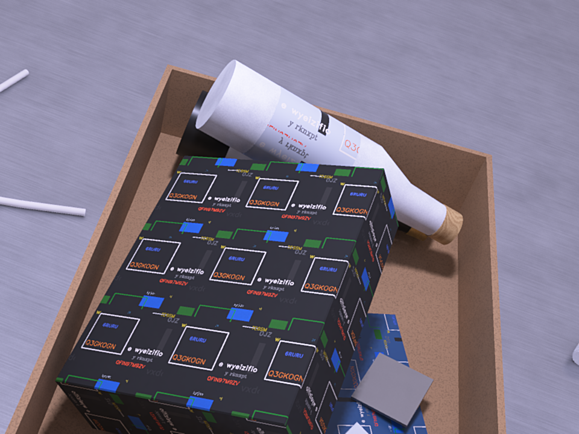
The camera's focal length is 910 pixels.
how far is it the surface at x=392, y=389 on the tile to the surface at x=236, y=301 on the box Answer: 16.2 cm
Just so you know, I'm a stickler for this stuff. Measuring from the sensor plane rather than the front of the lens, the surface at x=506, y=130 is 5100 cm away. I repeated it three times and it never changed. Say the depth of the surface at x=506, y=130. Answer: I think there's been a mix-up: it looks like 99.2 cm, not 5100 cm.
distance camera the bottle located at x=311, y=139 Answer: 69.3 cm
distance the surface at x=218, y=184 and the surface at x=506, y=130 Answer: 44.9 cm
